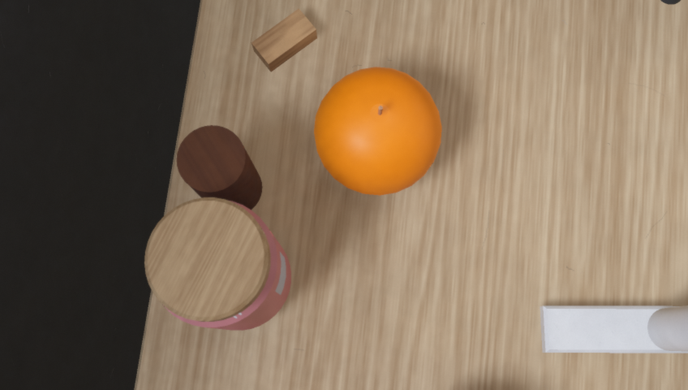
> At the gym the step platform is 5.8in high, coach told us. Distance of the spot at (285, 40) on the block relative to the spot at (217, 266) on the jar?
7.9in
